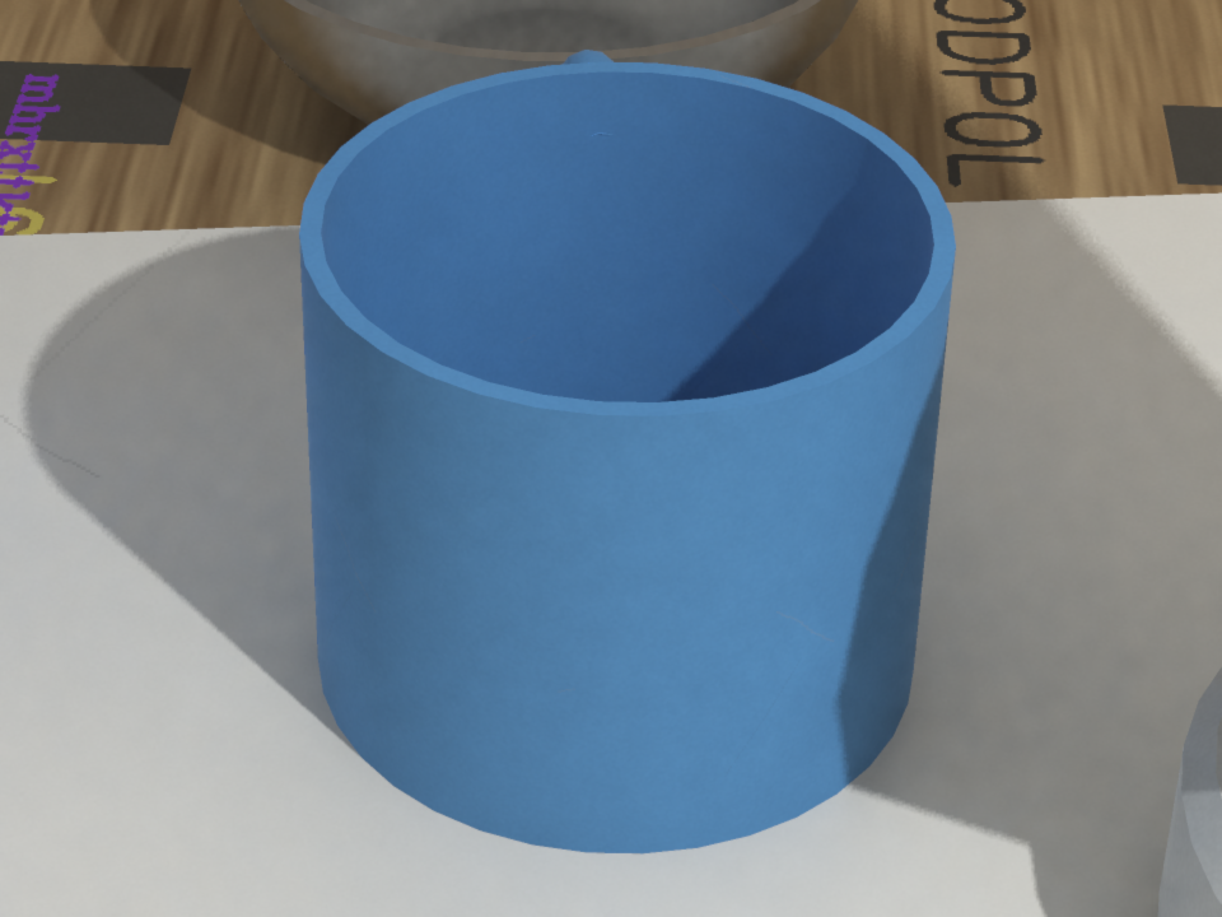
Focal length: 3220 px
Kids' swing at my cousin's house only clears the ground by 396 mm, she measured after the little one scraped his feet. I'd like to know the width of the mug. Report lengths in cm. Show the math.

Depth ≈ 45.4 cm
Endpoints: (308, 423), (930, 485)
Size in pixels = √((930 − 308)² + (485 − 423)²) = 625 px
Actual size = depth × size in pixels ÷ focal length = 45.4 × 625 ÷ 3220 = 8.8 cm
